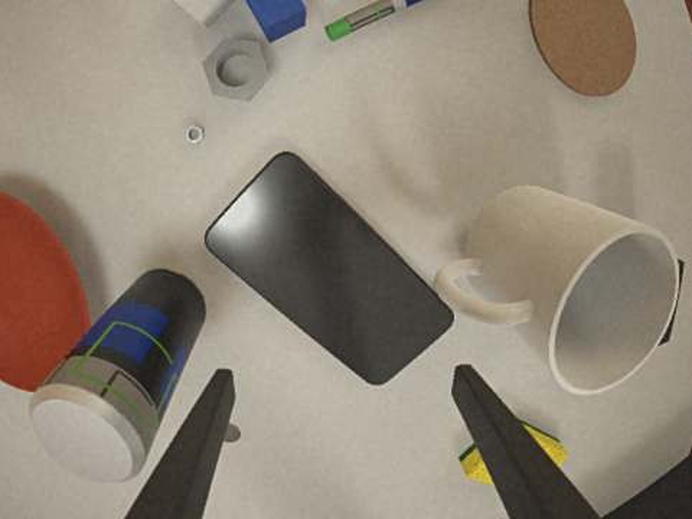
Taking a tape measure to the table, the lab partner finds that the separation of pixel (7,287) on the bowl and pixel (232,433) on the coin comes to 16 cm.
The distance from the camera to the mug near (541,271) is 13.2 cm.
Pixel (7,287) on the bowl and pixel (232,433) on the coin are 16 cm apart.
